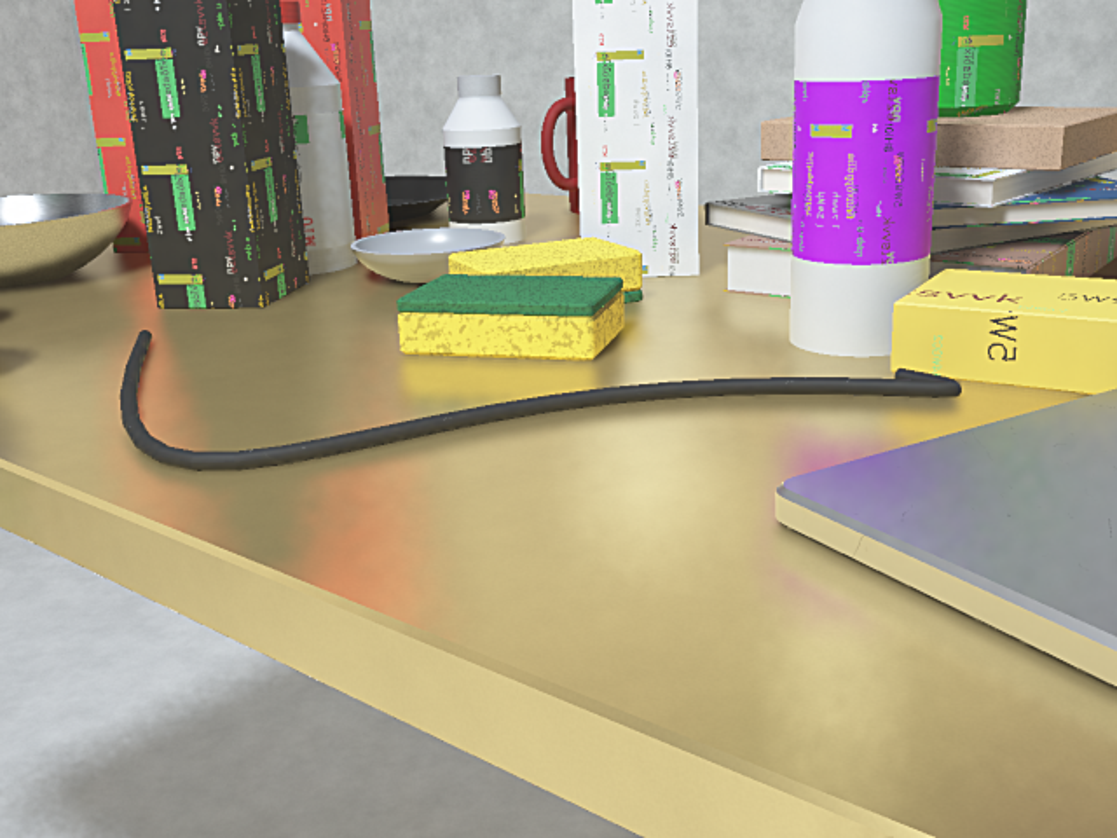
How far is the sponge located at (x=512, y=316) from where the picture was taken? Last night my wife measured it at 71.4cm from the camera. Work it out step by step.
Depth = 71.4 cm (as stated)
No estimate is needed, so the answer is 71.4 cm.
